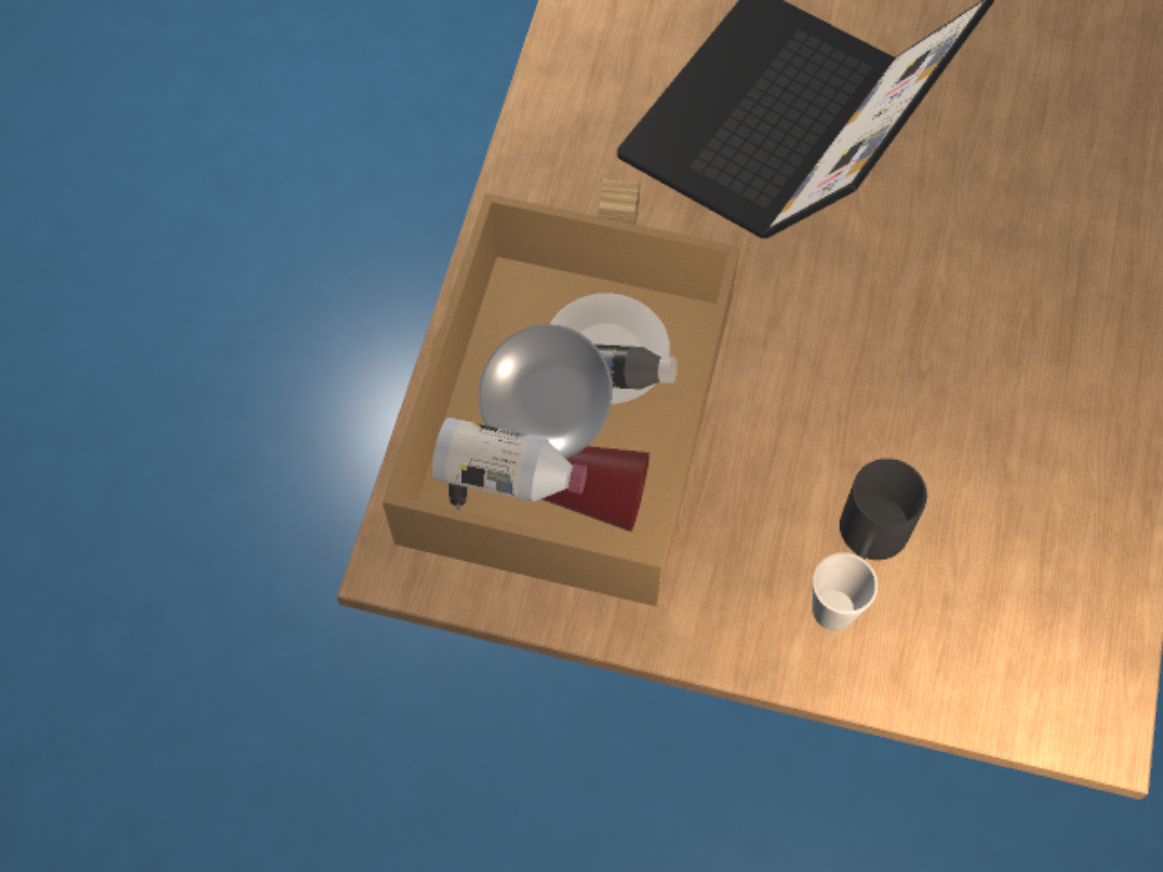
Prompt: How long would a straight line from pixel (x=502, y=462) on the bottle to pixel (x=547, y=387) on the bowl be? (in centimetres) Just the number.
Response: 14

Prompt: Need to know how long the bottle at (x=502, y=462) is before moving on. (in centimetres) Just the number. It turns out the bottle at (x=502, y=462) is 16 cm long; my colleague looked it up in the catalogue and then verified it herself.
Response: 16

